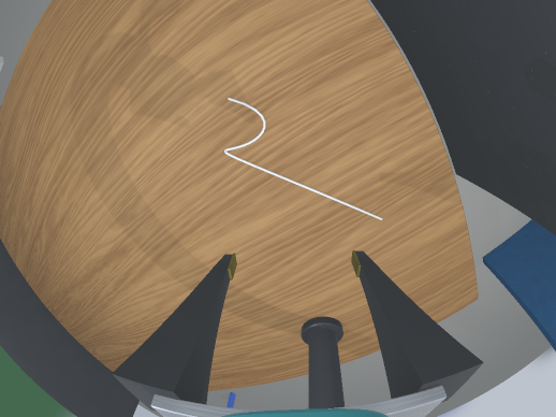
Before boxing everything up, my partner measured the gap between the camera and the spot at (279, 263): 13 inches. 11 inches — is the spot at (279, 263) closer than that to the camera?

no

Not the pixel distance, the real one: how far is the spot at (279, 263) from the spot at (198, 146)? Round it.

It comes to 7 inches.

